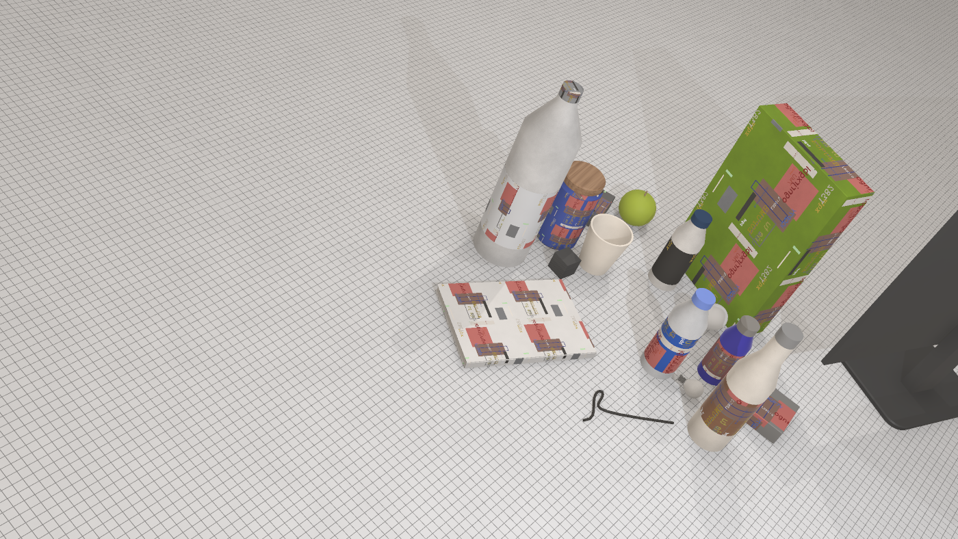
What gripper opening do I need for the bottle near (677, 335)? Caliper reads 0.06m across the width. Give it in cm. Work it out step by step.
True size ≈ 6.0 cm (as stated)
No estimate is needed, so the answer is 6.0 cm.
